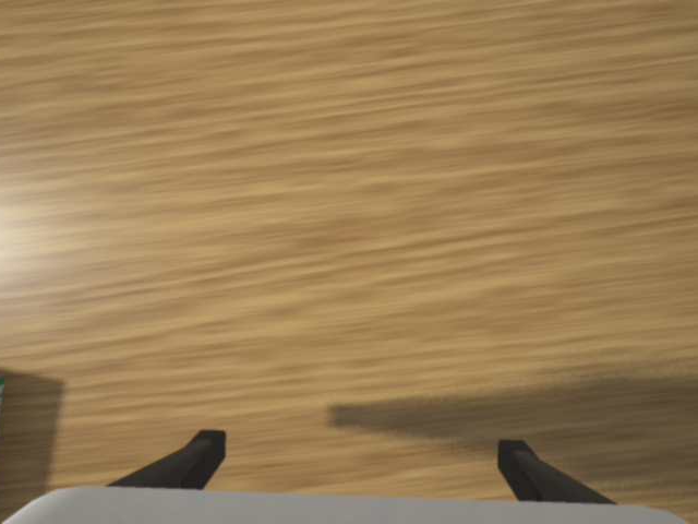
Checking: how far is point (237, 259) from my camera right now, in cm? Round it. It's about 17 cm away.
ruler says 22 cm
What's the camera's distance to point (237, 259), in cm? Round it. The answer is 22 cm.
